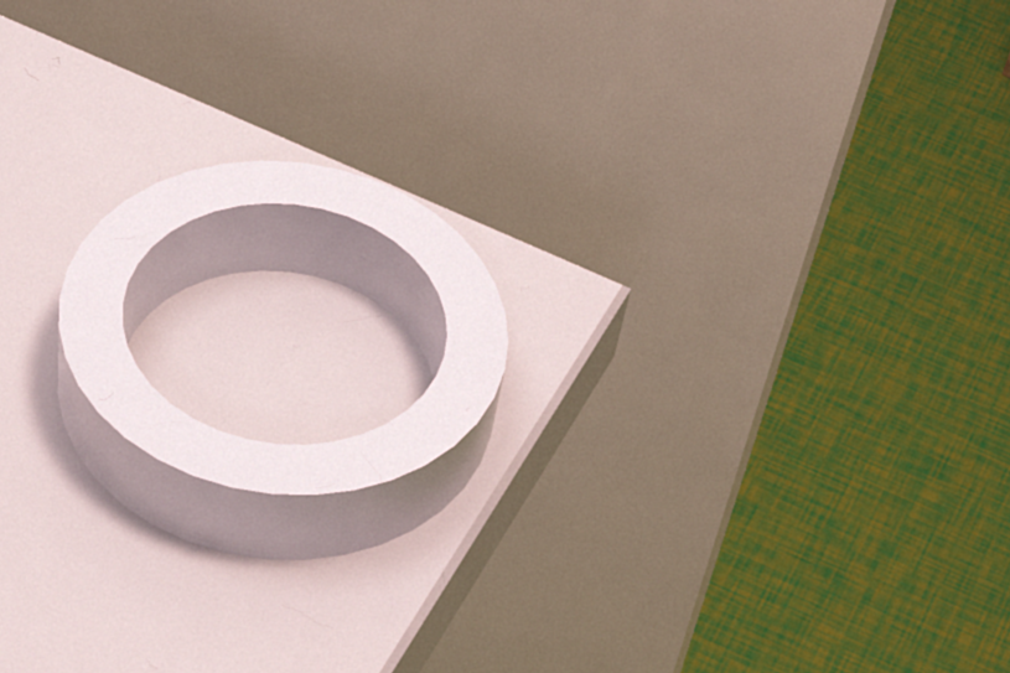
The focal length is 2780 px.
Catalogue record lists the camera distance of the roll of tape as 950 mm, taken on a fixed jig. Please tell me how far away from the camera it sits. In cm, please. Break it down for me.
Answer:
Depth = 95.0 cm (from the question)
There's nothing to calculate: the depth is 95.0 cm.
